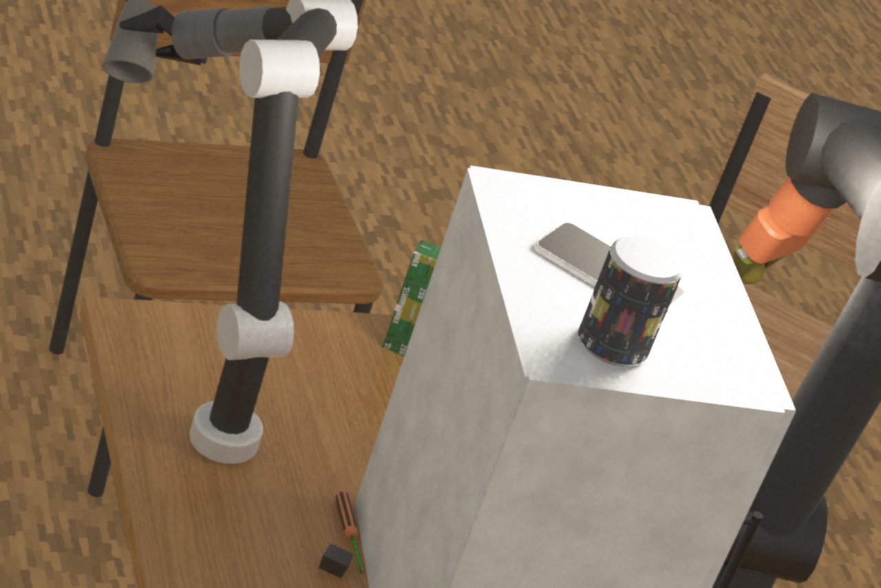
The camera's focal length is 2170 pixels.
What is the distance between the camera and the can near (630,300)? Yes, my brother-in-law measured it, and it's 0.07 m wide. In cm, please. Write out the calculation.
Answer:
True size = 7.0 cm, as given
Edges: (595, 286), (666, 315)
Apparent size = sqrt((666 - 595)^2 + (315 - 286)^2) = 77 px
Distance from the camera = focal length * true size / apparent size = 2170 * 7.0 / 77 = 197.3 cm
